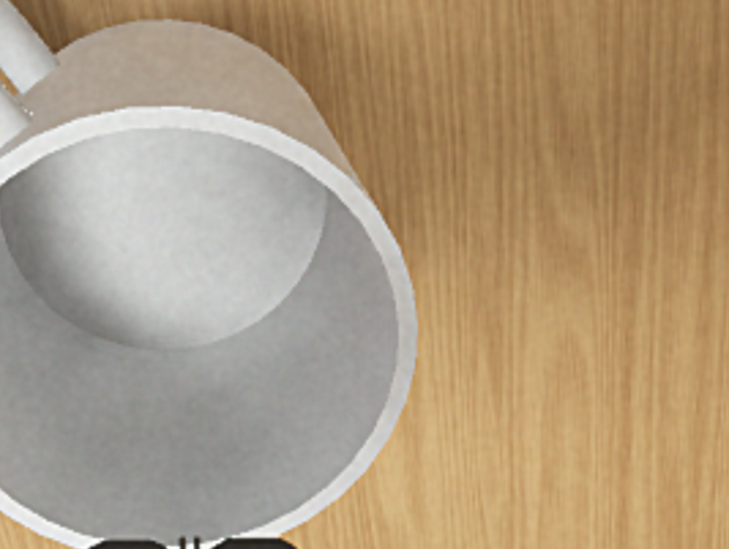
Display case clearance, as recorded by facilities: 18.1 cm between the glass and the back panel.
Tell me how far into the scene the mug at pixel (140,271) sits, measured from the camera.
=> 22.6 cm from the camera.
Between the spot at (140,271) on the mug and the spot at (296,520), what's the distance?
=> About 8.1 cm apart.
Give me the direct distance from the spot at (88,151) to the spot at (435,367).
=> Somewhere around 10.3 cm.
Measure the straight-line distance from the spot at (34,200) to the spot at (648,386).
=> They're about 16.4 cm apart.
